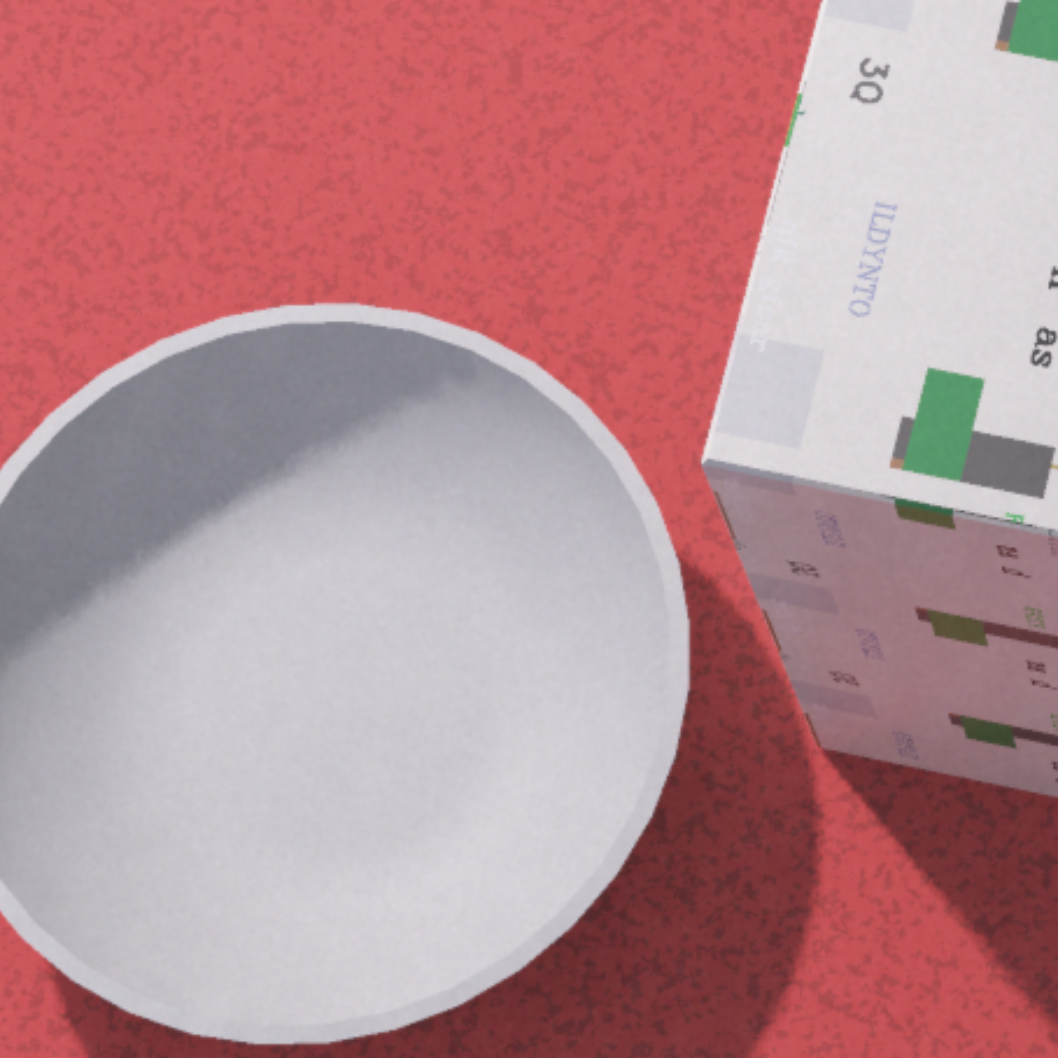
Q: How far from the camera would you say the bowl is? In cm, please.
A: About 94.2 cm.
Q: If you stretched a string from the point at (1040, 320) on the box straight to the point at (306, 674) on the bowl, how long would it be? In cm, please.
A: About 20.2 cm.
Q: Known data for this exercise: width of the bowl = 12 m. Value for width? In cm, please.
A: That 12 m doesn't fit this picture. I'd estimate 12 cm.
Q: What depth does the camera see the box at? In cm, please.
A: About 79.6 cm.
